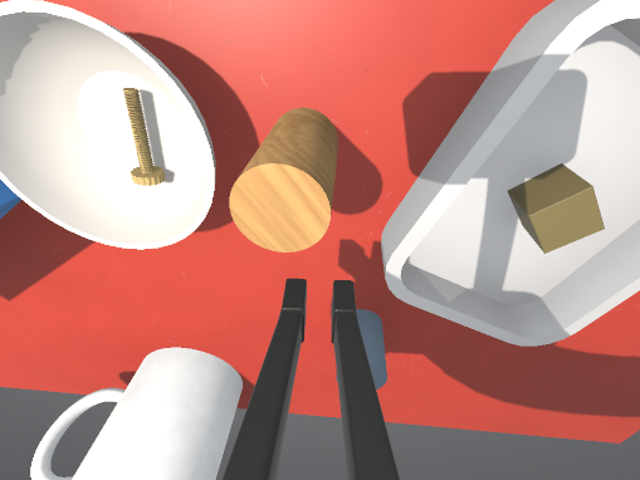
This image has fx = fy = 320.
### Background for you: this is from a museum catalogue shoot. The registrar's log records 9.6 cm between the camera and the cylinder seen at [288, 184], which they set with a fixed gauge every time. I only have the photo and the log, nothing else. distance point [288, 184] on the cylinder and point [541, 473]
273.4 cm

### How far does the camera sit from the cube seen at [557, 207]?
13.3 cm

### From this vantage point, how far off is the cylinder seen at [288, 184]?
9.6 cm

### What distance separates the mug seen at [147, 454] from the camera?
20 cm

